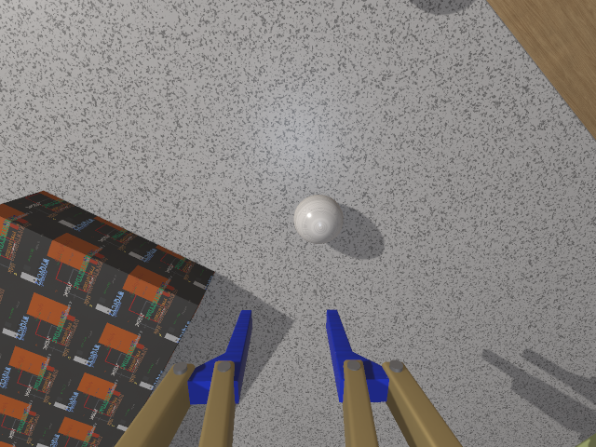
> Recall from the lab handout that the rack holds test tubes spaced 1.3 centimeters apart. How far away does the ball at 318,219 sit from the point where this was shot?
About 25.5 centimeters
